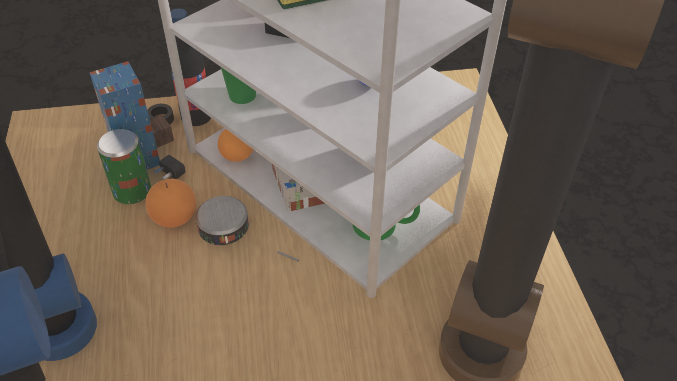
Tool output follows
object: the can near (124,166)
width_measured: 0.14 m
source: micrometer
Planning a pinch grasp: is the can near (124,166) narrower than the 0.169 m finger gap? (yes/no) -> yes
